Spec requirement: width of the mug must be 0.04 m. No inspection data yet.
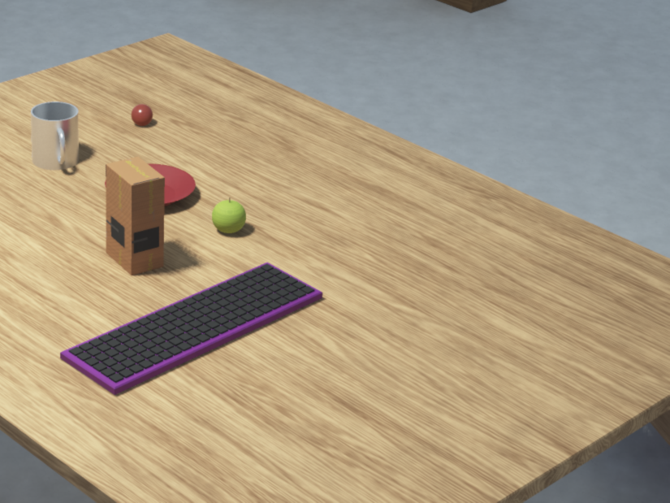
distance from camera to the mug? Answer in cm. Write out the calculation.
Real span ≈ 8.5 cm
Opposite edges: (32, 136), (78, 136)
Apparent span = 78 - 32 = 46 px
Focal length ≈ 1680 px
Depth = focal length × real span / apparent span = 1680 × 8.5 / 46 = 310.4 cm
